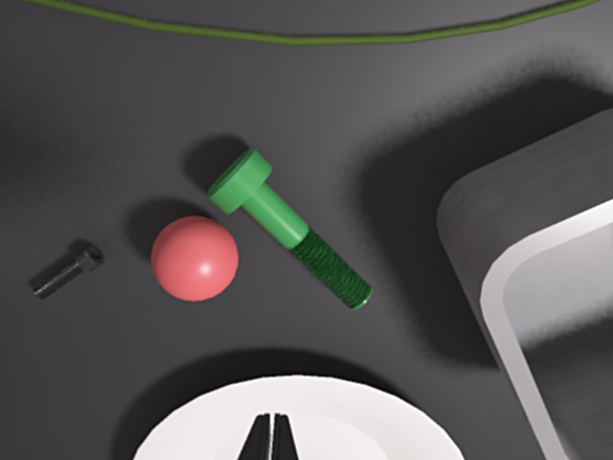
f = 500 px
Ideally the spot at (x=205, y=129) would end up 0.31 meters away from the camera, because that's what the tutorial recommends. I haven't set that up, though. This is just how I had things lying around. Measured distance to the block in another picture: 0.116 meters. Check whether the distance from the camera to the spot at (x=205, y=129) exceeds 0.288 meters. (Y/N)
N
